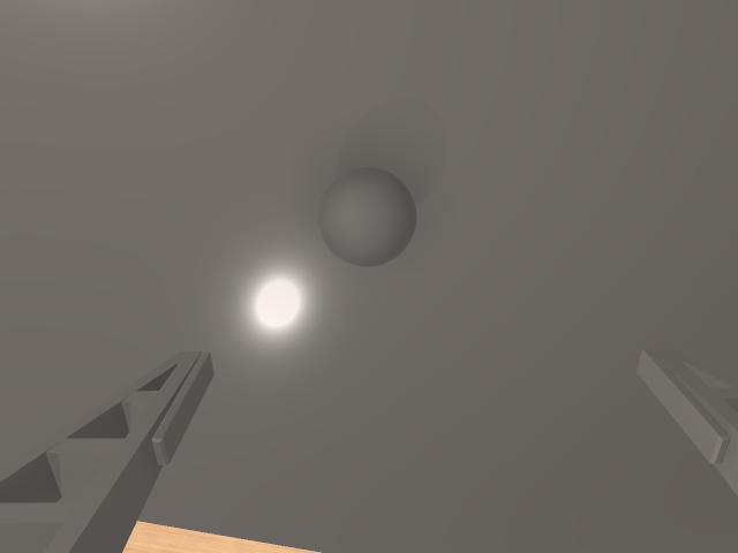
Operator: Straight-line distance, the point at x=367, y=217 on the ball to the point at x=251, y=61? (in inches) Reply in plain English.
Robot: I'd say 5.1 inches.
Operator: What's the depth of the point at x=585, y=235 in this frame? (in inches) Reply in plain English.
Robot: That's 14.5 inches.
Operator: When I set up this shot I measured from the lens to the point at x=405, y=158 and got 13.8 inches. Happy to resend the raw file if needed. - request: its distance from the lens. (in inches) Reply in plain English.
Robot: That's given as 13.8 inches.
